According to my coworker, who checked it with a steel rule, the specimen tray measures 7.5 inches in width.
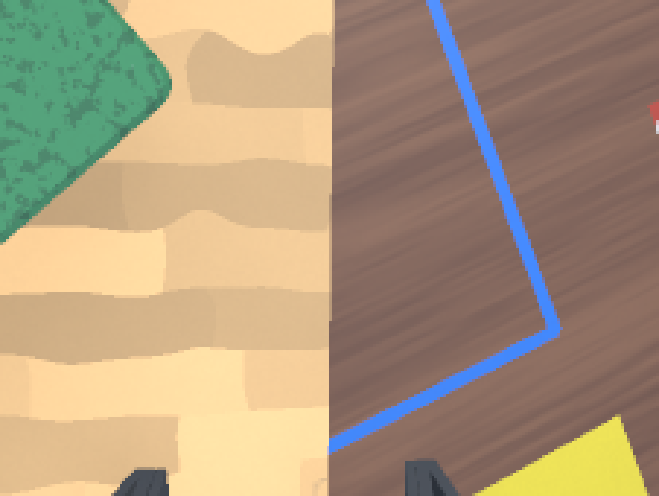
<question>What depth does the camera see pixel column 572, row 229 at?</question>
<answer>7.1 inches</answer>
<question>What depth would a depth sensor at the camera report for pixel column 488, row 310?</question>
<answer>7 inches</answer>
